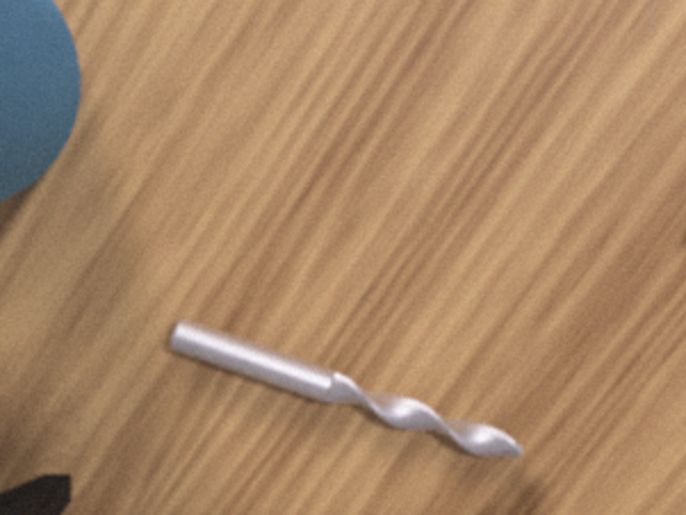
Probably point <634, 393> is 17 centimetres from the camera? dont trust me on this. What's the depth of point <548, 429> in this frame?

17.8 centimetres or so.

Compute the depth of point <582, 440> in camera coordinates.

About 17.9 centimetres.

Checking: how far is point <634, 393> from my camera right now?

Somewhere near 17.7 centimetres.

